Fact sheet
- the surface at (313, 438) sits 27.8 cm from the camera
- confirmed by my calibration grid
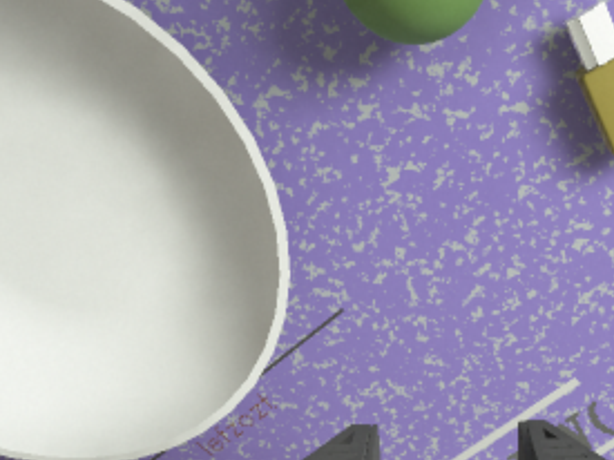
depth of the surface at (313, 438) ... 27.8 cm
